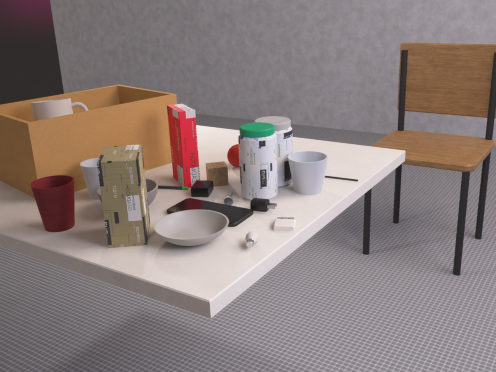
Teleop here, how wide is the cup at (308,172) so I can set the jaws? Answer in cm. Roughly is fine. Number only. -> 7
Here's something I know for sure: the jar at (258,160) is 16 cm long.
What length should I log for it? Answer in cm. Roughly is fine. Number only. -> 16
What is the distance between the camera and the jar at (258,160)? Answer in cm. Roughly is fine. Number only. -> 117
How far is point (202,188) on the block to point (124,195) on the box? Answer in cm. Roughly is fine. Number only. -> 27
